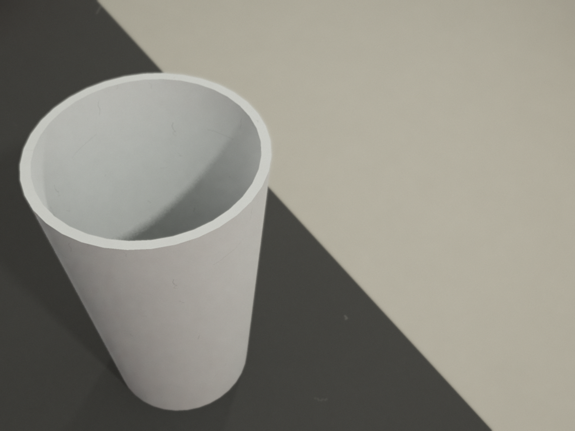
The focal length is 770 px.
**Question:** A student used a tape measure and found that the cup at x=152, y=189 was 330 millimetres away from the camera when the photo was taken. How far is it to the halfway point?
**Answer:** 165 millimetres

